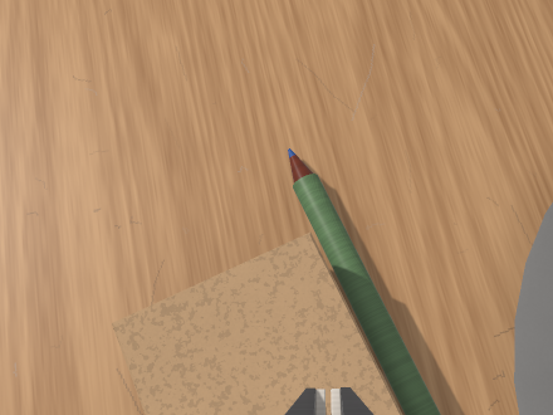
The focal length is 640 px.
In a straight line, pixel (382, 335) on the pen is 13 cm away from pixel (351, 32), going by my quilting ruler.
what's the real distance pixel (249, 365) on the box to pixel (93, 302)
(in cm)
It comes to 7.4 cm.

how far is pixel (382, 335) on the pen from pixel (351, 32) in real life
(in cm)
It's 13 cm.

